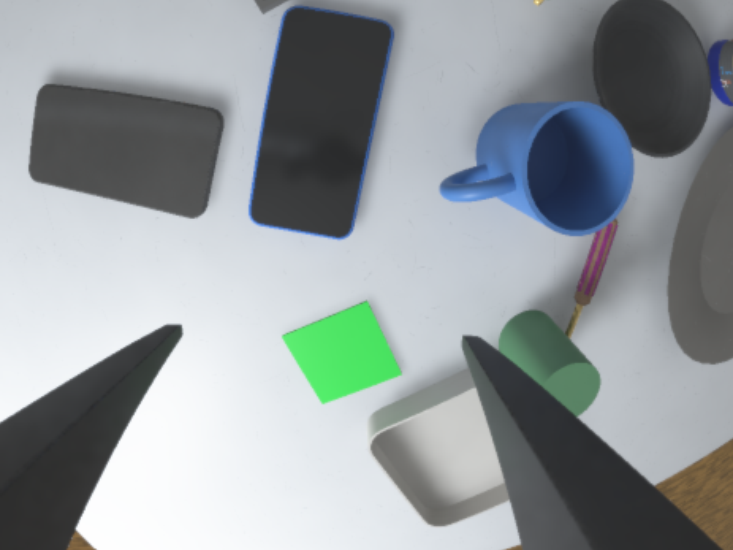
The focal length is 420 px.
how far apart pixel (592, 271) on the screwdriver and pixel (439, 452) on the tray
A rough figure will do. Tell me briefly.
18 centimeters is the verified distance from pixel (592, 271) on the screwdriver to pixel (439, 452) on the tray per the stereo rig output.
Straight line: 18 centimeters.
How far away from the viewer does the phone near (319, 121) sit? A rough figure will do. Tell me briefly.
Depth: 22 centimeters.
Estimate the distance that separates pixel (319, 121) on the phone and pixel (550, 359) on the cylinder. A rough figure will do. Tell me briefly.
Straight line: 18 centimeters.
